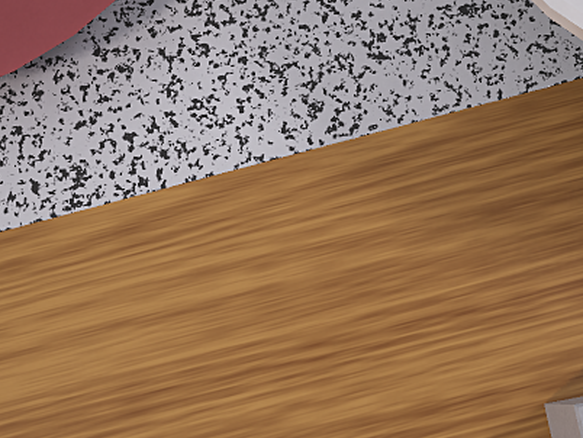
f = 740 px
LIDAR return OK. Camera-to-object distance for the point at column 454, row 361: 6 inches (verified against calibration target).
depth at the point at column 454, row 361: 6 inches
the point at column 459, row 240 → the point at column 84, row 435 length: 4 inches
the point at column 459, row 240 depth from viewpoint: 6 inches
